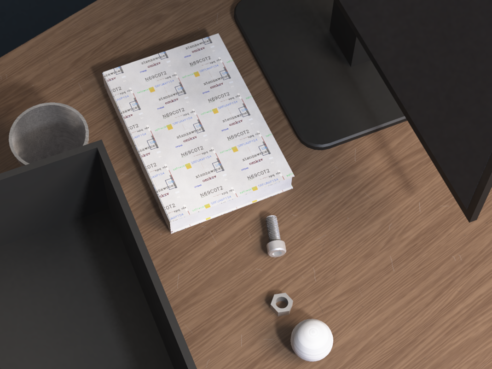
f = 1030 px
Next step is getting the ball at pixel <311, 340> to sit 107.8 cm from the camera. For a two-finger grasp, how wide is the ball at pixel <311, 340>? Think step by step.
Depth ~ 95.5 cm
Endpoints: (296, 325), (326, 355)
Size in the image = sqrt((326 - 296)**2 + (355 - 325)**2) = 42 px
Actual size = depth * size in the image / focal length = 95.5 * 42 / 1030 = 3.9 cm
